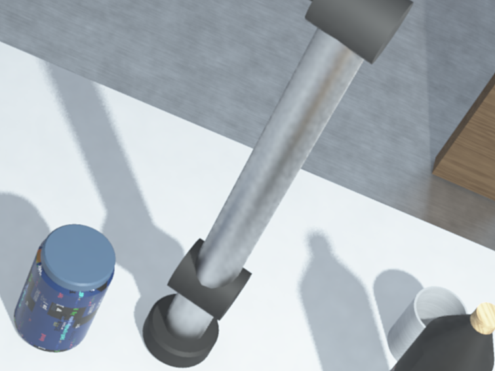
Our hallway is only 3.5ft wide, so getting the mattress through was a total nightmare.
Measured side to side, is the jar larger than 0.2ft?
yes
